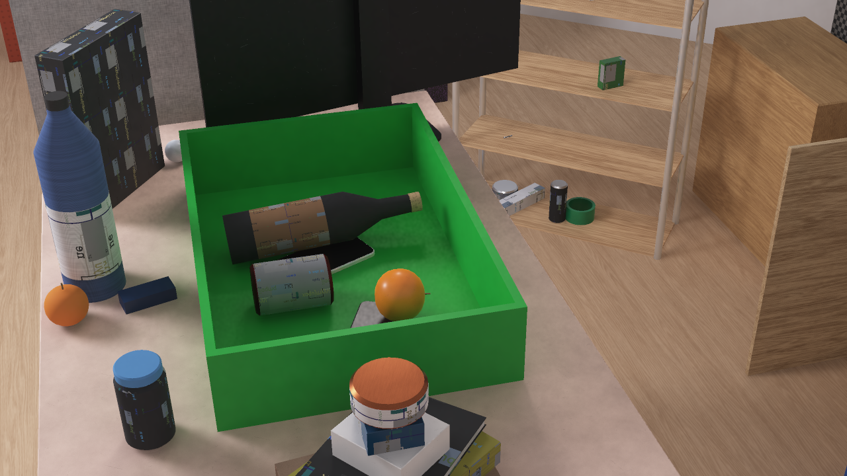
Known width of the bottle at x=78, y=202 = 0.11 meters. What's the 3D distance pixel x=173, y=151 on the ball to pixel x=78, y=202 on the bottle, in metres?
0.55 meters.
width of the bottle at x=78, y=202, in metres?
0.11 meters.
